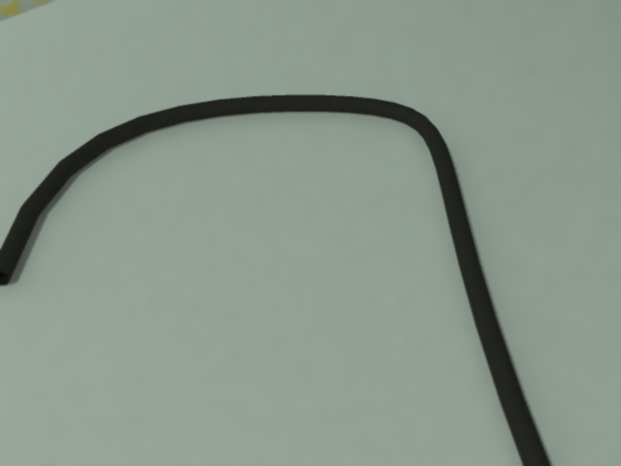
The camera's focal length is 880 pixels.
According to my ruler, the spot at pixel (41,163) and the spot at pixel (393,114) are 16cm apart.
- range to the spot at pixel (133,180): 37.7cm
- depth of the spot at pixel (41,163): 38.4cm
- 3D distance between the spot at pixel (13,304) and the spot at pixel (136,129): 10.8cm
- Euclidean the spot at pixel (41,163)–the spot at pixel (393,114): 16cm
